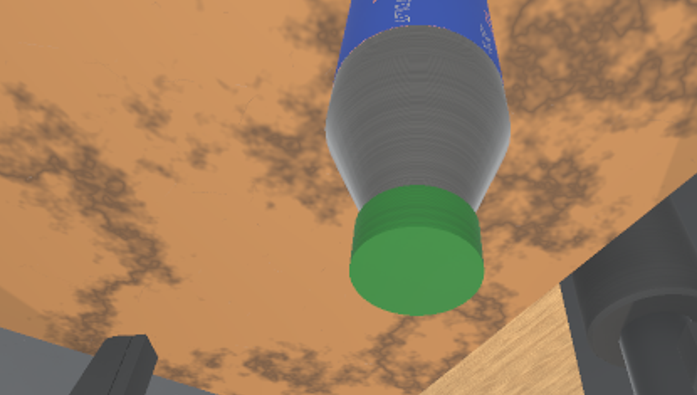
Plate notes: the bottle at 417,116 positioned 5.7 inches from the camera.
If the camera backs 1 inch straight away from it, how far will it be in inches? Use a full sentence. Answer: That comes to 6.7 inches.
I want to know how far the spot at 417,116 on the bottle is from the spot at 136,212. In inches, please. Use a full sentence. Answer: The direct distance between the spot at 417,116 on the bottle and the spot at 136,212 works out to 10.7 inches.
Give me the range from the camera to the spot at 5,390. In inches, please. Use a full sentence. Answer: The distance between the lens and the spot at 5,390 is 22.4 inches.
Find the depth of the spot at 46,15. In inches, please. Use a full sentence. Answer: The camera is separated from the spot at 46,15 by 11.5 inches.
